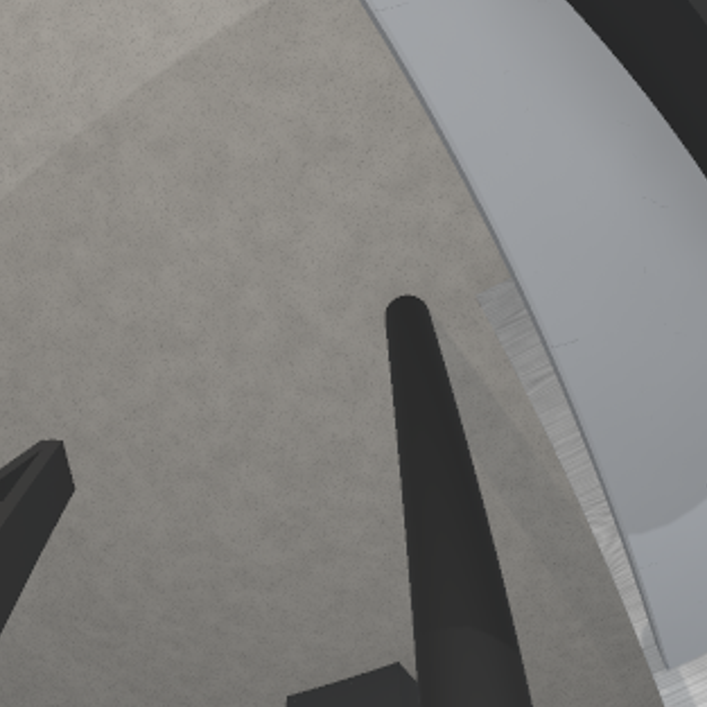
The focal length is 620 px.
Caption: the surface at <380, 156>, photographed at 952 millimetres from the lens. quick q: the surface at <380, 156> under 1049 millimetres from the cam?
yes

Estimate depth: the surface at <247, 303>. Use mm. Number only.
1054

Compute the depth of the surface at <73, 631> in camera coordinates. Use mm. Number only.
1421

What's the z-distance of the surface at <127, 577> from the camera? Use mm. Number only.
1325

